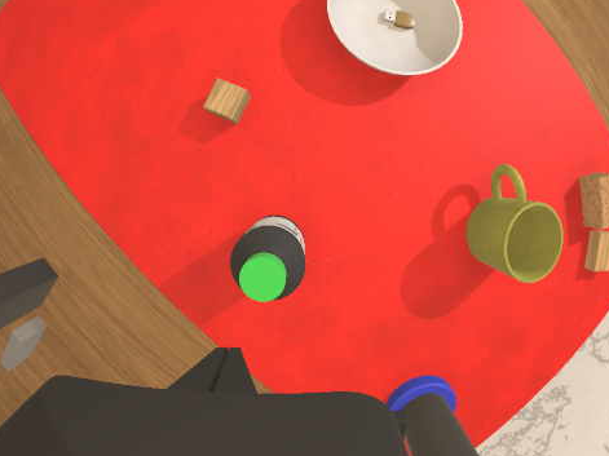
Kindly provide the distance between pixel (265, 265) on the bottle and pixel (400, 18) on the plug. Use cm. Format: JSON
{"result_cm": 27.9}
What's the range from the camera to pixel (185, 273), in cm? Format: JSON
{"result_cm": 33.6}
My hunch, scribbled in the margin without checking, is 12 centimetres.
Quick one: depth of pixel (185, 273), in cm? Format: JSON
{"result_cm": 33.6}
